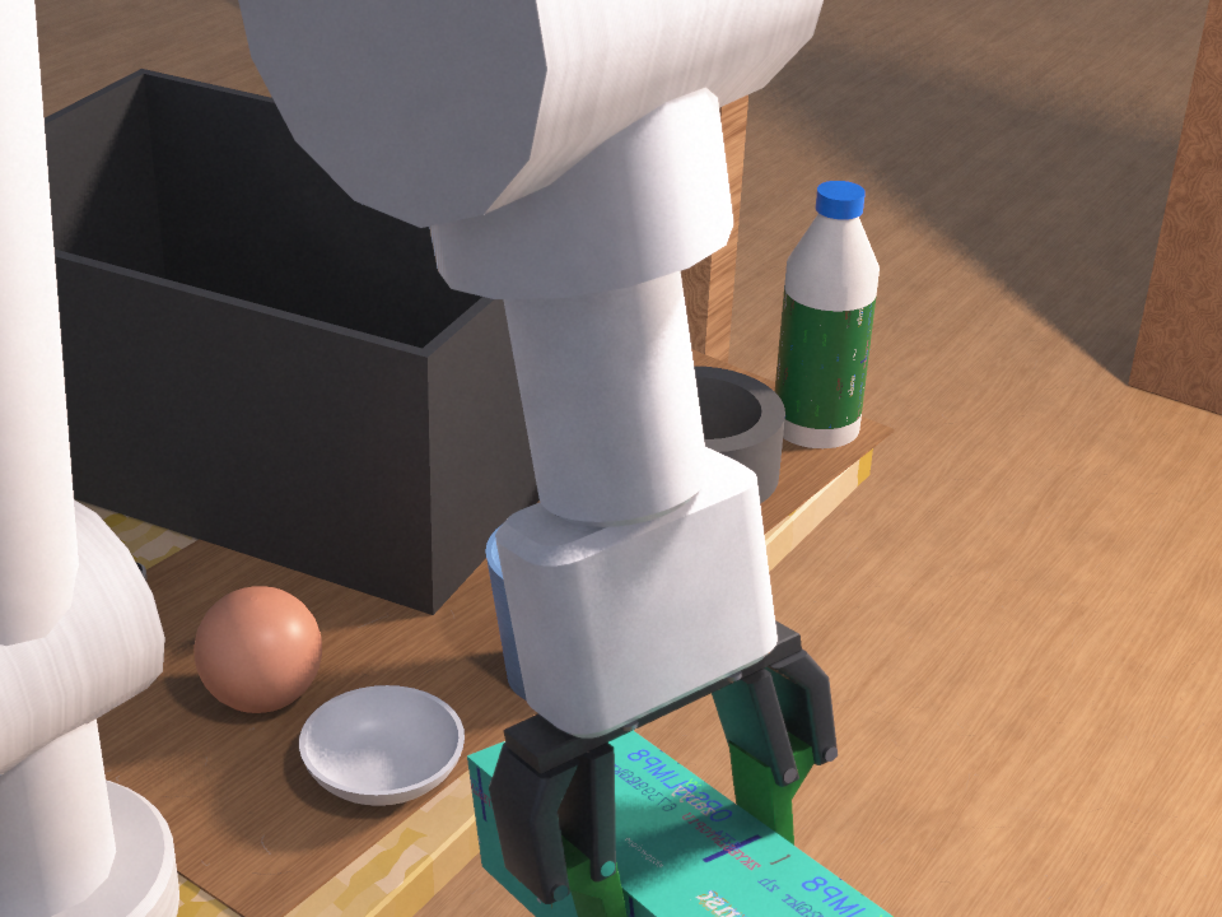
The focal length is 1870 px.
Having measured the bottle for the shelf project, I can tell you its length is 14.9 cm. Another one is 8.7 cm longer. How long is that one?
23.6 cm.
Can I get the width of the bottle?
4.8 cm.
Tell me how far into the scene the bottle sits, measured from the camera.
98.9 cm.
